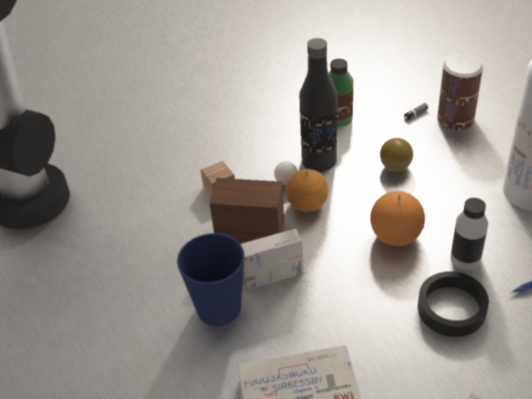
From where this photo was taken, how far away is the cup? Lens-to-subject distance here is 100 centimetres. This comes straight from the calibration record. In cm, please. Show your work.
Distance = 100.0 cm (given)
Answer: 100.0 cm
